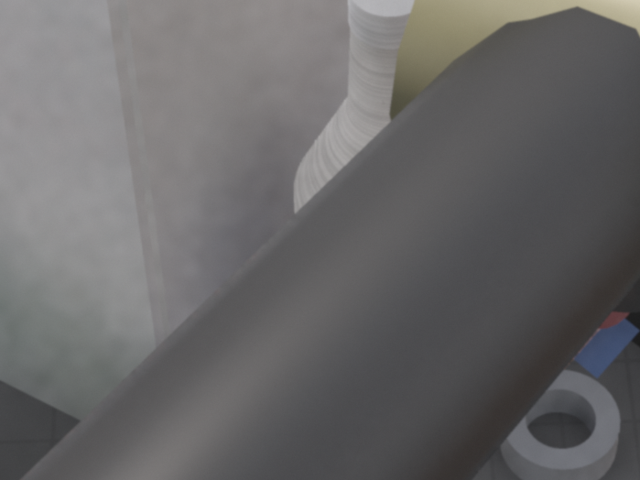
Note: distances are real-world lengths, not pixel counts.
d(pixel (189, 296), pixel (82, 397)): 101 mm.
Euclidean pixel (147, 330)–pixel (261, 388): 465 mm.
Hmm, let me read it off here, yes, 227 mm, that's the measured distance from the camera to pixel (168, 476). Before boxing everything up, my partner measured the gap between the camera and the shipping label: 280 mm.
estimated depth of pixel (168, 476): 227 mm.
